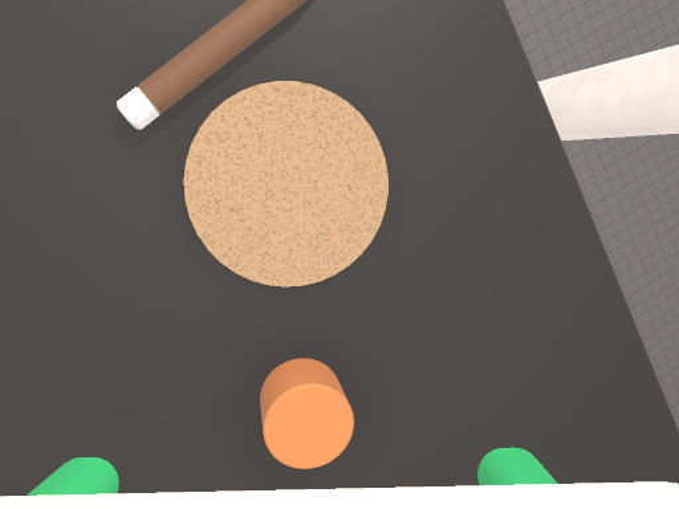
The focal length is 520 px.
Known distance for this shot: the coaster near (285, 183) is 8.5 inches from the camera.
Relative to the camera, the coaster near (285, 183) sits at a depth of 8.5 inches.
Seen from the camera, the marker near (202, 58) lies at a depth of 7.6 inches.
